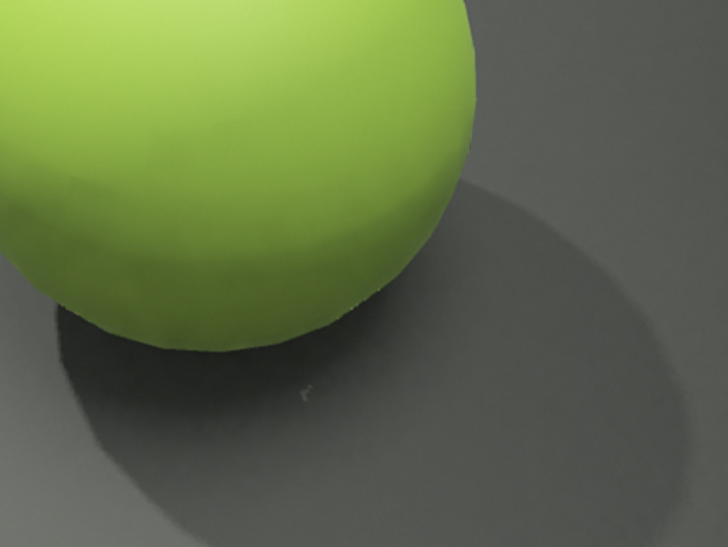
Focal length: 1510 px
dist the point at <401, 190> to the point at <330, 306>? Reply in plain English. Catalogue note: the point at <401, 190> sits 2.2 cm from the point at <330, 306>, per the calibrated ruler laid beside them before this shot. The stated value is 2.2 cm.
